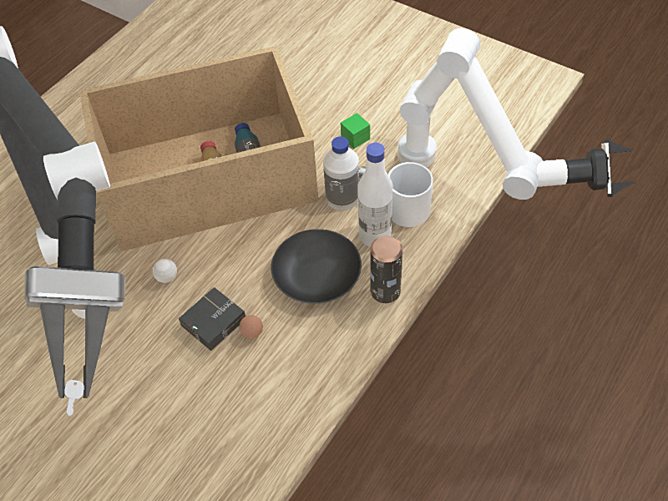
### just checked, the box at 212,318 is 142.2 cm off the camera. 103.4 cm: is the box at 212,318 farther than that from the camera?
yes

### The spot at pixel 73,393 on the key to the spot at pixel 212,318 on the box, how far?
44.8 cm

